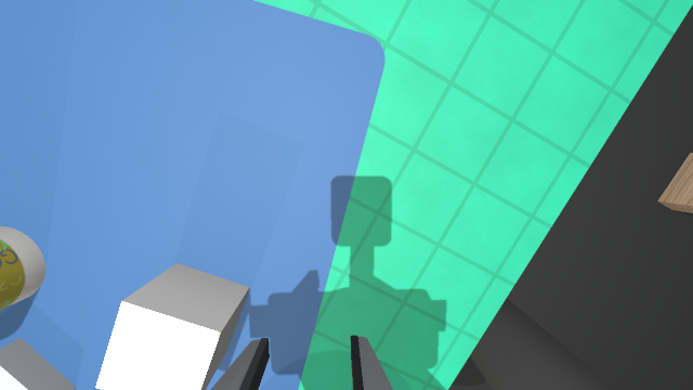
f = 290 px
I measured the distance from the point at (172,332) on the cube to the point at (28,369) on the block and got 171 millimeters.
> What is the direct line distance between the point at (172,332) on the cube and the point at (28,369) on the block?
171 millimeters.
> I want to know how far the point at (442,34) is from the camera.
229 millimeters.
